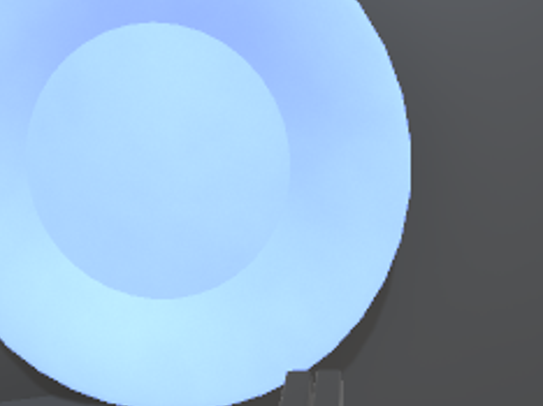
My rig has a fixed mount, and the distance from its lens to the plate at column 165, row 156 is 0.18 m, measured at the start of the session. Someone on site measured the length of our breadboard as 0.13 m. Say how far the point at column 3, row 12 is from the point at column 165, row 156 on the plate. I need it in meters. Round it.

About 0.07 m.

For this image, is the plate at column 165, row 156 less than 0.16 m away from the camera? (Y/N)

N.

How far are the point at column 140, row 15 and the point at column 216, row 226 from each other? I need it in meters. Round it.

About 0.07 m.

